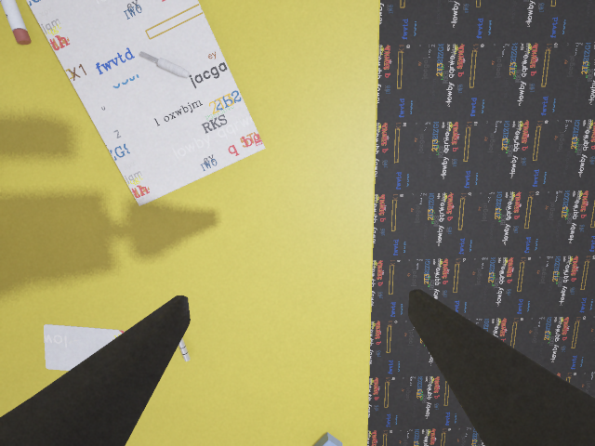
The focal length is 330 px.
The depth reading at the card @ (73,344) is 35.8cm.
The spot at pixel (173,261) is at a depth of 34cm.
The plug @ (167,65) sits 28.7cm from the camera.
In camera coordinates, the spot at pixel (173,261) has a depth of 34cm.
